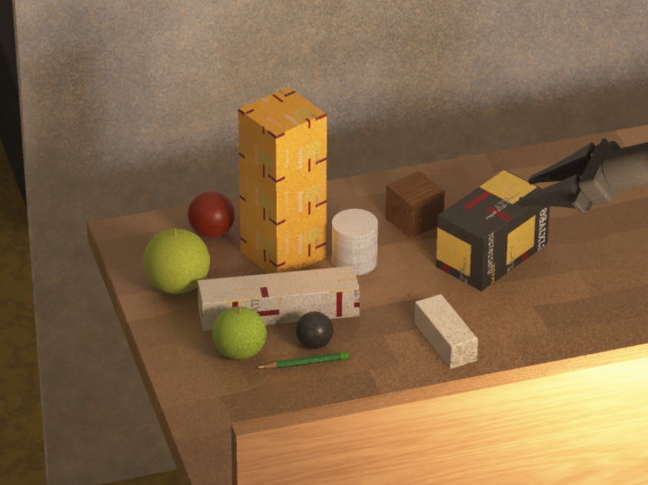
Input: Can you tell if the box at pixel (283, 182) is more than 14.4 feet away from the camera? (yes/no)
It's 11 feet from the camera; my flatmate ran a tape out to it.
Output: no
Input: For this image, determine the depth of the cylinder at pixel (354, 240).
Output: approx. 11.2 feet
